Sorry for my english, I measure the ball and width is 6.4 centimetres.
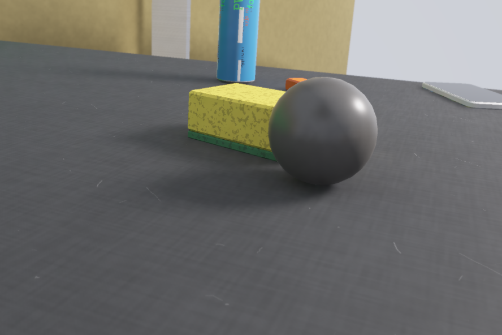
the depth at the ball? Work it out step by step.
Physical span = 6.4 cm (from the question)
Endpoints: (268, 131), (377, 131)
Span in the image = 377 - 268 = 109 px
Focal length ≈ 500 px
Distance = focal length * physical span / span in the image = 500 * 6.4 / 109 = 29.4 cm
